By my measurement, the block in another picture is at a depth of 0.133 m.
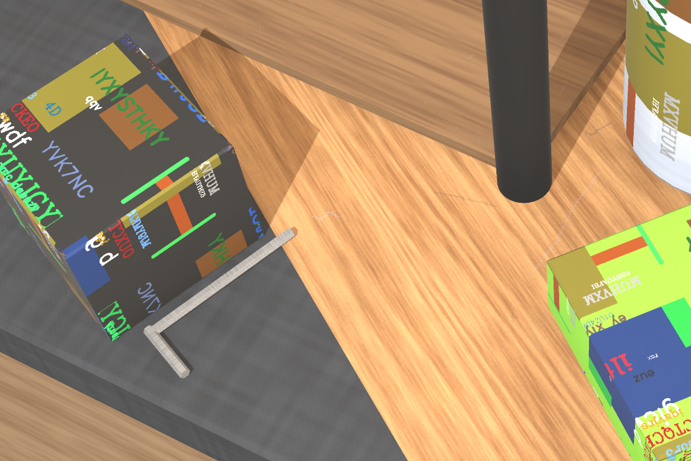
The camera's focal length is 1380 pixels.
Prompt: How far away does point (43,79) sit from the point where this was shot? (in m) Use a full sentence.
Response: The distance from the camera to point (43,79) is 0.522 m.

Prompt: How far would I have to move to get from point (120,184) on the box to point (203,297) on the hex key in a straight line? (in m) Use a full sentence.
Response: Going straight from point (120,184) on the box to point (203,297) on the hex key covers 0.052 m.

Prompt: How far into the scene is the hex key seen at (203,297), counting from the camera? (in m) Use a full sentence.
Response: Along the camera's viewing axis, the hex key seen at (203,297) is 0.453 m out.

